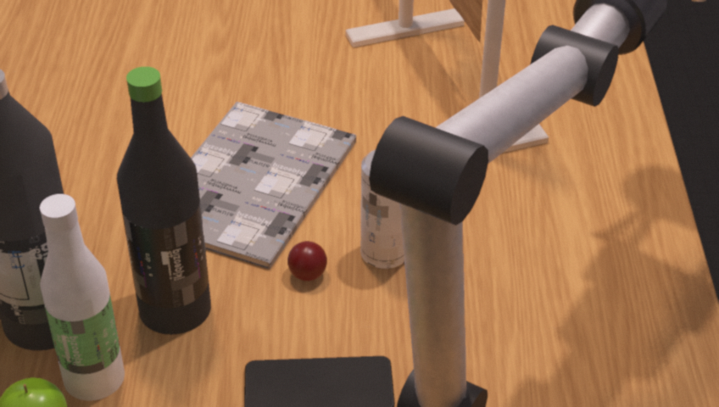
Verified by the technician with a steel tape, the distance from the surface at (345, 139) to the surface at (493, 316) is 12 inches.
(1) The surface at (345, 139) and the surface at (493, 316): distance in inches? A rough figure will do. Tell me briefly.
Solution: According to the information above, 12 inches.
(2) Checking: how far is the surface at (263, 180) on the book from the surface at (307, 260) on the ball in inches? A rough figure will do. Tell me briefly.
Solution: Straight line: 6 inches.
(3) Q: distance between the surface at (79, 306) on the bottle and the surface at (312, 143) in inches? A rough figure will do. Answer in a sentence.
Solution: I get 17 inches.
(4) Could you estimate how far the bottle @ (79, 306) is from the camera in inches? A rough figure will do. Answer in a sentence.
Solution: It's 42 inches away.
